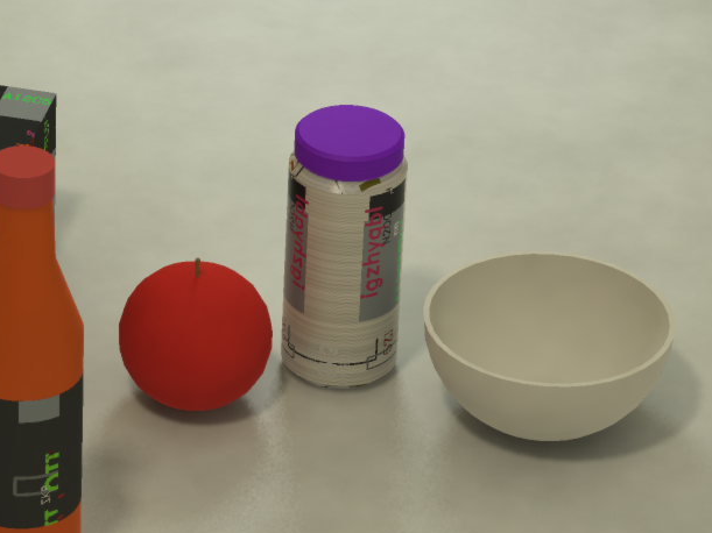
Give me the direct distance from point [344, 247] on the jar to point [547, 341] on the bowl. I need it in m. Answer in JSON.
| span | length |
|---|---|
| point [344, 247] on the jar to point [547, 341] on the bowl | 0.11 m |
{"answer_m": 0.11}
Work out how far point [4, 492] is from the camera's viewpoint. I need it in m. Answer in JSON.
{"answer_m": 1.84}
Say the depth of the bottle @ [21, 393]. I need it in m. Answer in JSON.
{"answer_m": 1.82}
